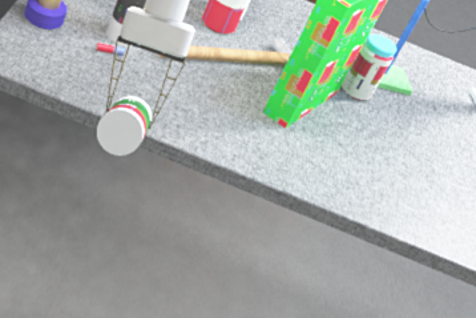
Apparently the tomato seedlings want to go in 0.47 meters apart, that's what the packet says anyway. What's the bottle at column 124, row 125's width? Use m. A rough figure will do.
Approximately 0.05 meters.
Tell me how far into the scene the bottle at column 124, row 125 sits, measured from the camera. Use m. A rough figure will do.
Approximately 1.11 meters.
